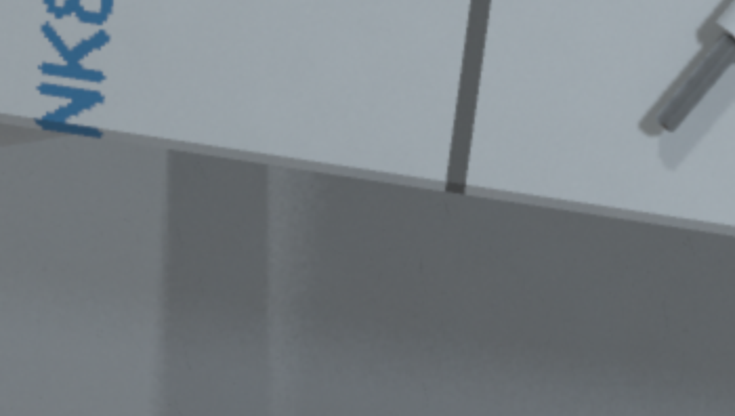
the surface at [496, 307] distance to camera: 111 cm
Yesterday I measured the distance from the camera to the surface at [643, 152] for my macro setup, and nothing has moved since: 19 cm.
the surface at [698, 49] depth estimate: 19 cm
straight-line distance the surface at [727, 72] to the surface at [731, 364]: 95 cm
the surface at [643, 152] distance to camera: 19 cm
